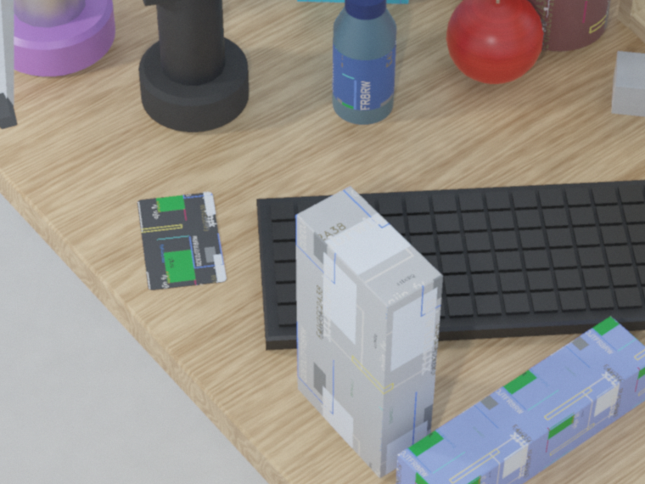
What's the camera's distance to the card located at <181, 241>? 1.34m.
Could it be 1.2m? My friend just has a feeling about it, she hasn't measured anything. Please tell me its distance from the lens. 1.34m.
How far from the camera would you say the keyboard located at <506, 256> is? 1.31m.
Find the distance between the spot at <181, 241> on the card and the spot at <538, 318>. 0.26m.
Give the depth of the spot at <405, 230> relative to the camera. 1.33m.
